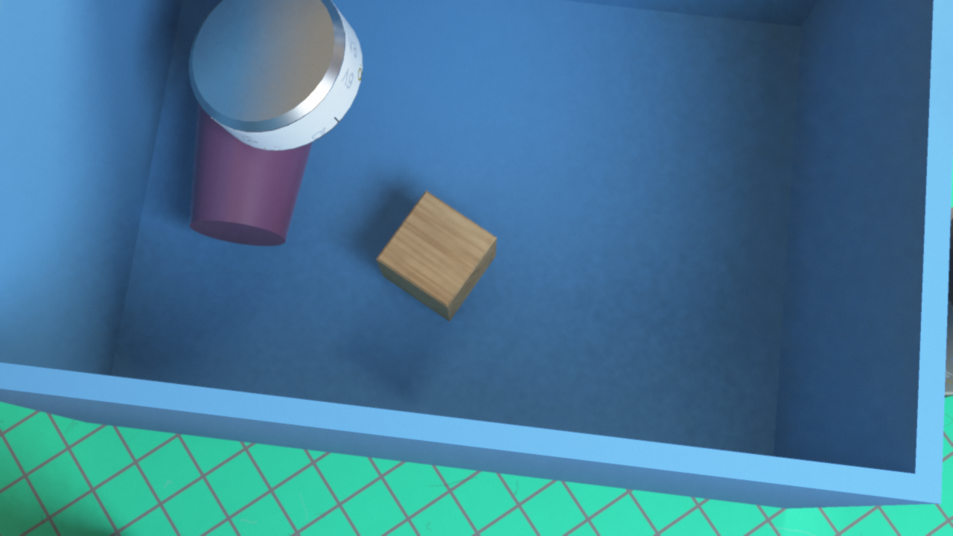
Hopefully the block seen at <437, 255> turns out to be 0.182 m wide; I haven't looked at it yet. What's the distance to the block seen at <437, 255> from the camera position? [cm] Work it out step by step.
Actual size: about 5.3 cm
Edge pixels: (398, 228), (476, 282)
Size in pixels = sqrt((476 - 398)^2 + (282 - 228)^2) = 95 px
Focal length: about 1140 px
Distance = focal length * actual size / size in pixels = 1140 * 5.3 / 95 = 63.6 cm
